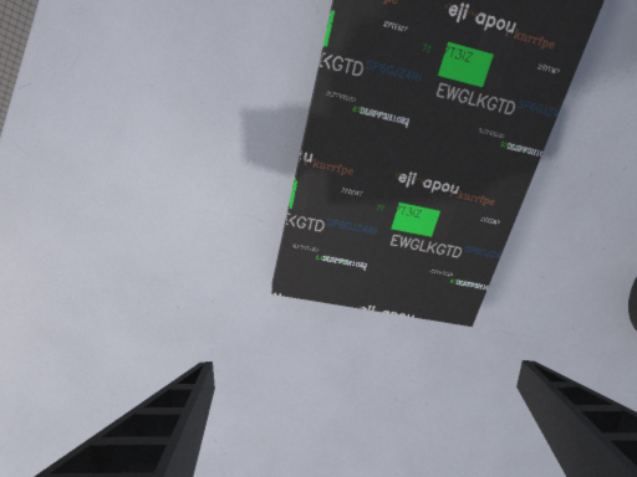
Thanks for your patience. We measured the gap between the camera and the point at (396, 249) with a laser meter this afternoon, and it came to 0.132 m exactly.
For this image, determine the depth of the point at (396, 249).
0.132 m.
